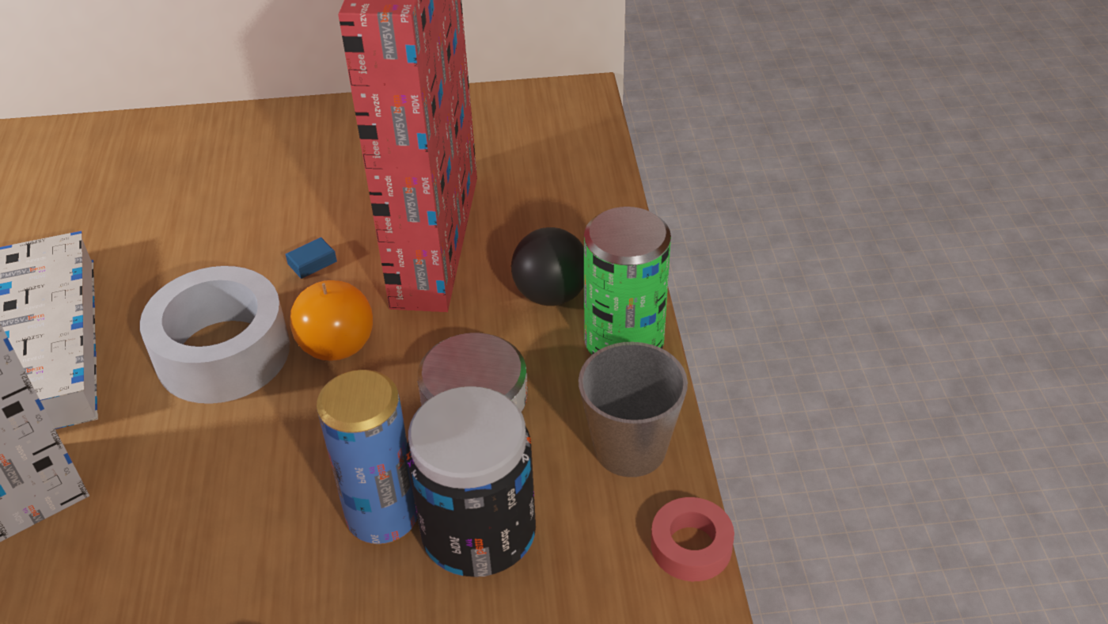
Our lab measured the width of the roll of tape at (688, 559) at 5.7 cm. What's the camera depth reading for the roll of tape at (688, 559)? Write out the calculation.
Actual size = 5.7 cm (your figure)
Endpoints: (651, 536), (733, 542)
Size in the image = √((733 - 651)² + (542 - 536)²) = 82 px
Focal length ≈ 1150 px
Depth = focal length · actual size / size in the image = 1150 · 5.7 / 82 = 79.9 cm
